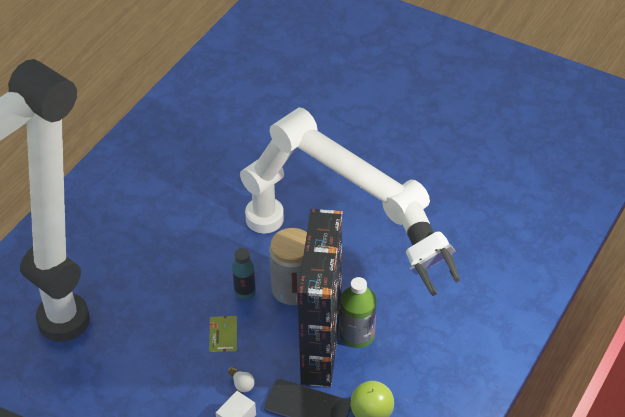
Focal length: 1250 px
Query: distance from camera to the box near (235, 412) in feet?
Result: 7.5 feet.
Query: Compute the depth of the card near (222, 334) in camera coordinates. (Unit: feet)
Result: The card near (222, 334) sits about 8.1 feet away.
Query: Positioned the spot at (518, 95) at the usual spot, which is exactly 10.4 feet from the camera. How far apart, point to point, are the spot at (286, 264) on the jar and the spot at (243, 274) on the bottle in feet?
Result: It comes to 0.4 feet.
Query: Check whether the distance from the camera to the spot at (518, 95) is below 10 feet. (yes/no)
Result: No
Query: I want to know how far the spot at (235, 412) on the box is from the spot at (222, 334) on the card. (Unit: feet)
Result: 0.8 feet
